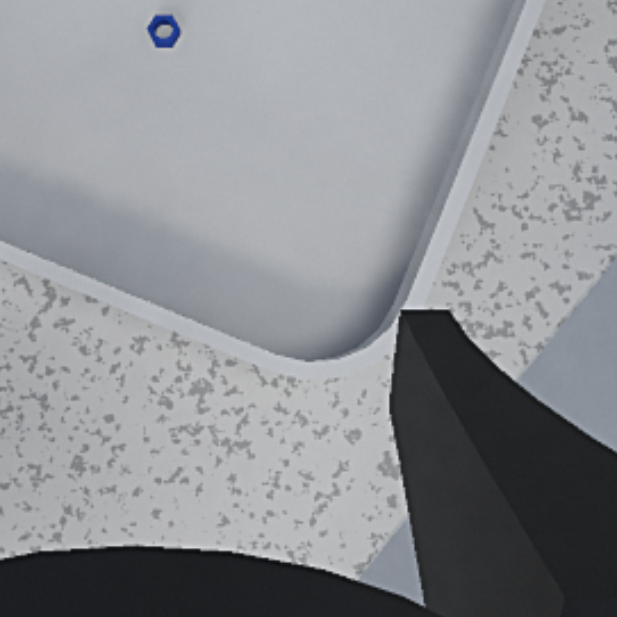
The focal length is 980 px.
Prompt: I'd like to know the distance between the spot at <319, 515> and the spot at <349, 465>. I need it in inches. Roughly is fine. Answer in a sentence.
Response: The 3D distance between the spot at <319, 515> and the spot at <349, 465> comes to 1 in.

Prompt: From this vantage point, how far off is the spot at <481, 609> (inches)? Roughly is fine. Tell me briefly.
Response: The scene depth at the spot at <481, 609> is 4 in.

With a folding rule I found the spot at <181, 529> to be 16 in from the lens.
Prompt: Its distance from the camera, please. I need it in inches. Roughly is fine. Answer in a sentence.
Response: The distance between the lens and the spot at <181, 529> is 16 in.

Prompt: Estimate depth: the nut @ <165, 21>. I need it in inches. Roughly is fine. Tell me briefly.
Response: The camera is separated from the nut @ <165, 21> by 16 in.

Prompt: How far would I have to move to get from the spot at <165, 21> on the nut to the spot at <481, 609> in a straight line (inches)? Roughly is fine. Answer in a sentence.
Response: The spot at <165, 21> on the nut and the spot at <481, 609> are 14 in apart.

